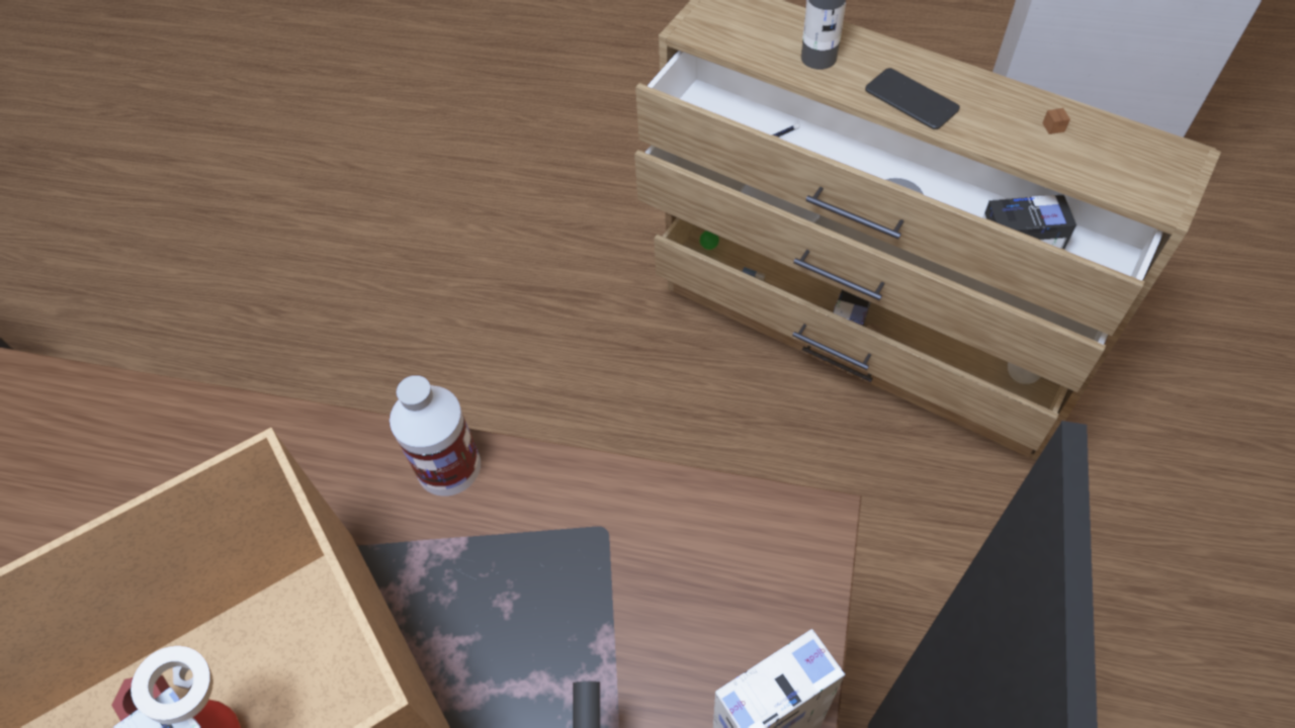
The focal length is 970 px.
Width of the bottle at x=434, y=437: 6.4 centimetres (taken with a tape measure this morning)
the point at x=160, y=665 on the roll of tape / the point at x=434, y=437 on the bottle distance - 28.6 centimetres.
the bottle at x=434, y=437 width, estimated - 6.4 centimetres.
